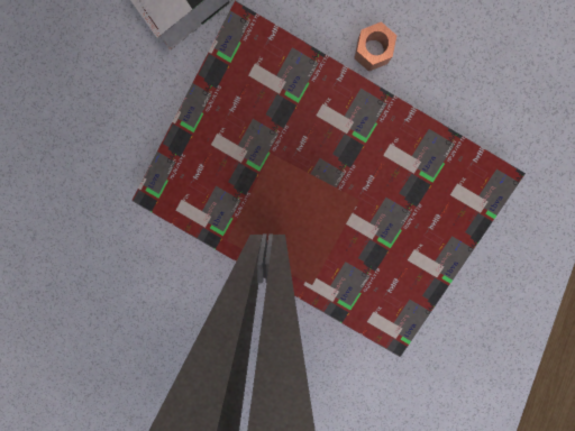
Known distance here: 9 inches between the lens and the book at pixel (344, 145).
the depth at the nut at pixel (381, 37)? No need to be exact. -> 9 inches
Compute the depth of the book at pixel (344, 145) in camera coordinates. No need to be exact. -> 9 inches
